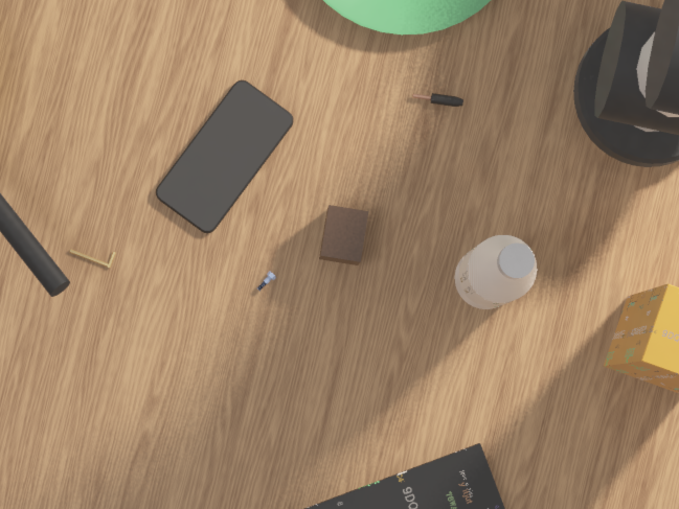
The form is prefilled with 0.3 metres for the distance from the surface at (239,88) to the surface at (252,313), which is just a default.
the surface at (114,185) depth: 2 metres
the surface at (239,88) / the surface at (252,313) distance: 0.2 metres
